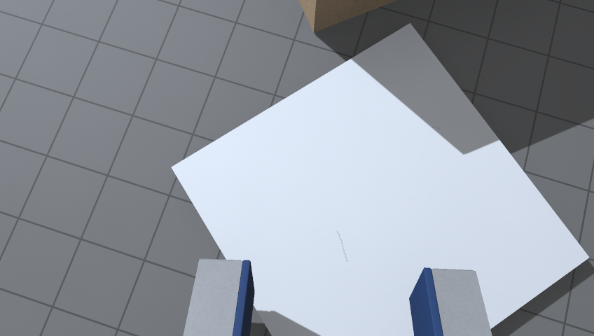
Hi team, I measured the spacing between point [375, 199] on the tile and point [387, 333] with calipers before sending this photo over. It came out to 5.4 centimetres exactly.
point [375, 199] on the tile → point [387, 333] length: 5.4 centimetres
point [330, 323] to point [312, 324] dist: 0.7 centimetres
